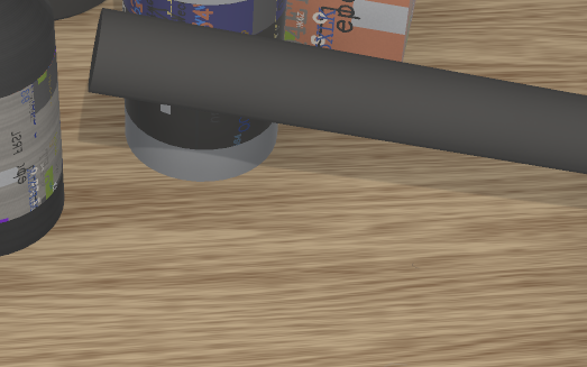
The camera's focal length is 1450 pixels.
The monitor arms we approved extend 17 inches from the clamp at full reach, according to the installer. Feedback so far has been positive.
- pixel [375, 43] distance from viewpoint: 21 inches
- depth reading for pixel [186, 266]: 19 inches
